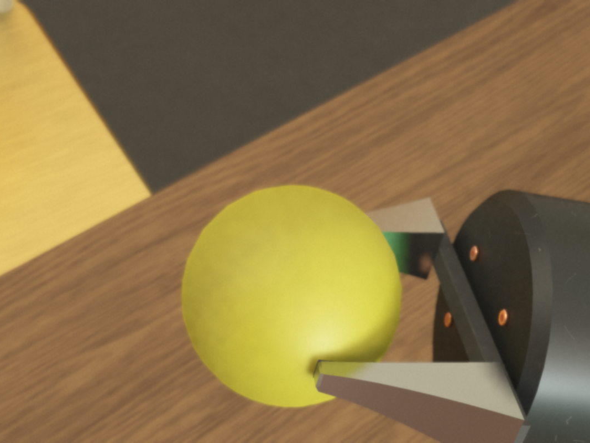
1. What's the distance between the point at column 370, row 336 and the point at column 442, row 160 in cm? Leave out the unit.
40.8
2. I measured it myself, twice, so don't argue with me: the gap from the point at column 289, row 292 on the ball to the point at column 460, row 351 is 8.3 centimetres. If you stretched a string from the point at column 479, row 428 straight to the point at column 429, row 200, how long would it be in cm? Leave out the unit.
11
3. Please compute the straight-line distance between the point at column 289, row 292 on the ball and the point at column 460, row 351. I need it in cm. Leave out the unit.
8.3
